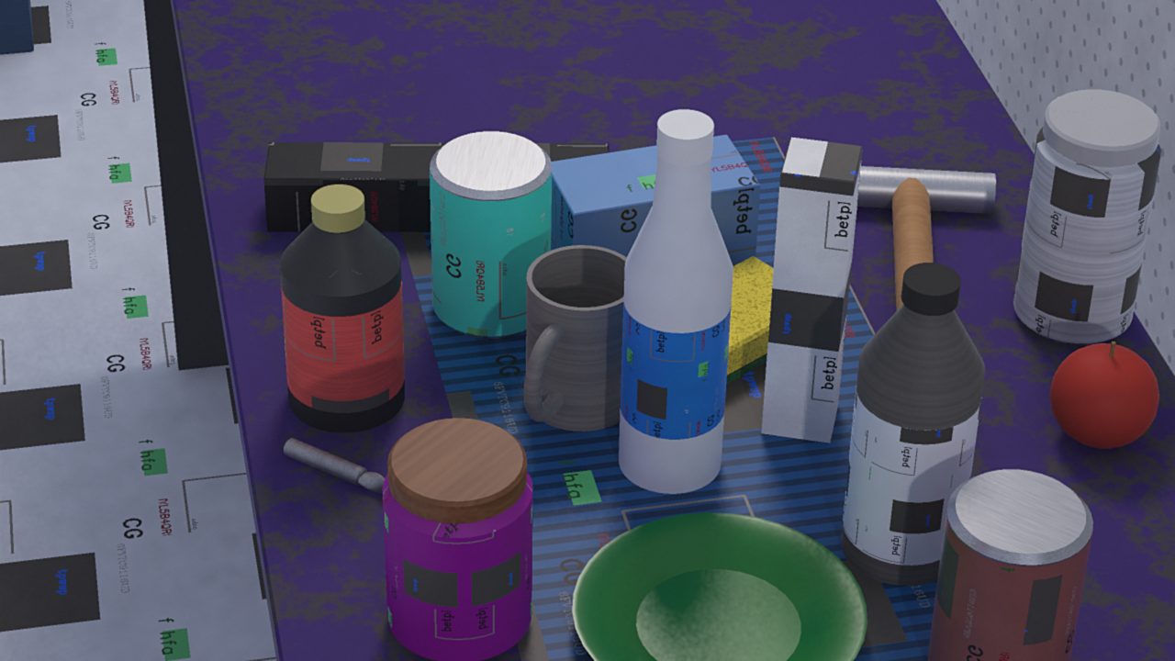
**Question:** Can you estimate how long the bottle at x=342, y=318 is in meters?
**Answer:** Looks like 0.15 m.

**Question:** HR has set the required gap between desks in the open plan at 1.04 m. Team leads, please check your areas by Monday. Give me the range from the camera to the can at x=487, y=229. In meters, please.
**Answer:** Approximately 1.57 m.

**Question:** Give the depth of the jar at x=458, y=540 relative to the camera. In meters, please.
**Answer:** Estimated at 1.33 m.

